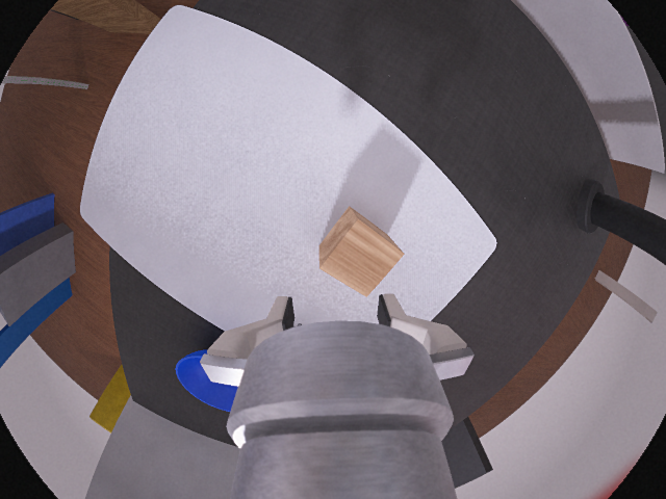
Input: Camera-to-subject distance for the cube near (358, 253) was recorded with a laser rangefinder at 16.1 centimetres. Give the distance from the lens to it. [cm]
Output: 16.1 centimetres
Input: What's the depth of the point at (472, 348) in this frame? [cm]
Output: 28.5 centimetres
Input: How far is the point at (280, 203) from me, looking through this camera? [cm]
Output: 18.8 centimetres
